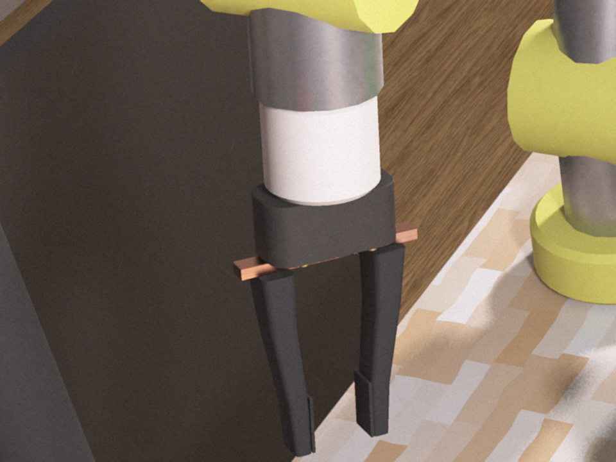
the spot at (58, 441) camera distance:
873 millimetres
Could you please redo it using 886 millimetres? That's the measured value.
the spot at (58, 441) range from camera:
886 millimetres
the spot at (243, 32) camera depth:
1667 millimetres
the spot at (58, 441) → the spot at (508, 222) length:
633 millimetres
